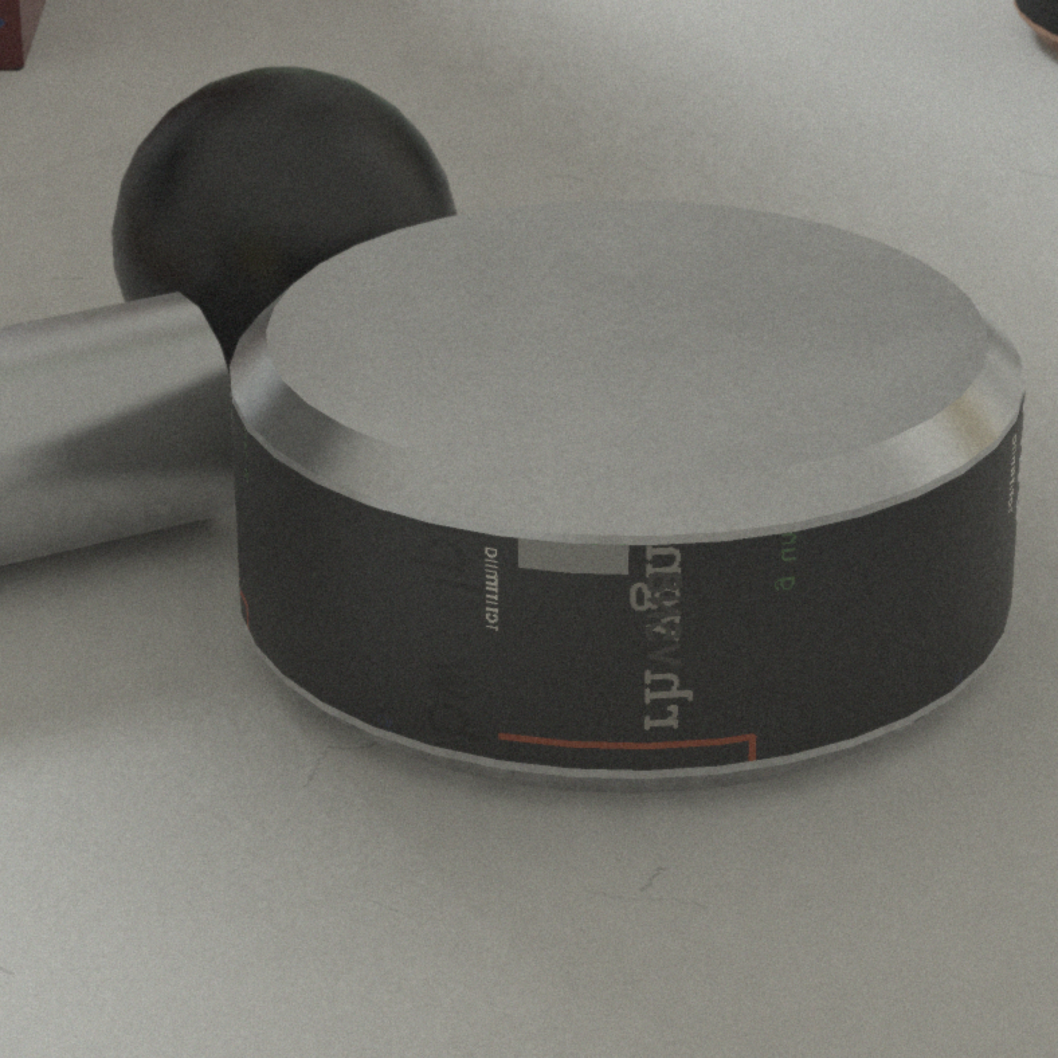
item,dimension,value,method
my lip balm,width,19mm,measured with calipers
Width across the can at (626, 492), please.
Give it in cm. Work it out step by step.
Depth ≈ 35.9 cm
Opposite edges: (235, 496), (1018, 496)
Apparent span = 1018 - 235 = 783 px
Focal length ≈ 3430 px
True span = depth * apparent span / focal length = 35.9 * 783 / 3430 = 8.2 cm
